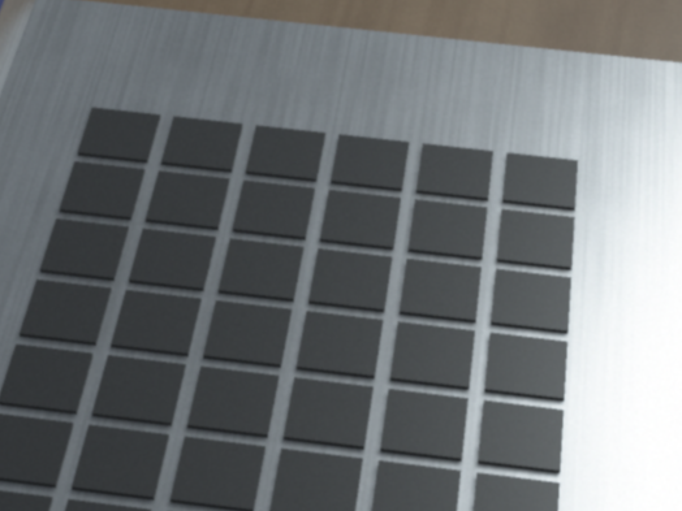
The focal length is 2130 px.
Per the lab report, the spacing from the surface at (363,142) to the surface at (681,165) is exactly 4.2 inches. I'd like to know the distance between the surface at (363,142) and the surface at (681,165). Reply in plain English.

From what you told me, 4.2 inches.

